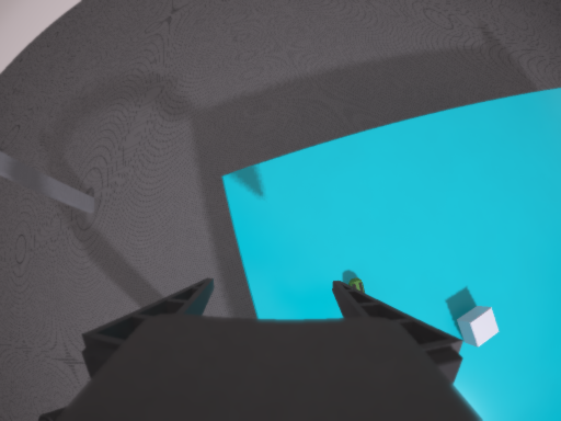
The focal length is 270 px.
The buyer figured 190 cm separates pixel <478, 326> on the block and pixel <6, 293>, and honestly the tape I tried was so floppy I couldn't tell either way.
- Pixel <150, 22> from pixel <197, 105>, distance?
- approximately 121.4 cm
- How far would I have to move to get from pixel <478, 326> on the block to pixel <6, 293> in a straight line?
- approximately 249.5 cm
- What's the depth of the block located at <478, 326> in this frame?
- approximately 18.2 cm
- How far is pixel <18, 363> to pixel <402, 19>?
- approximately 348.9 cm
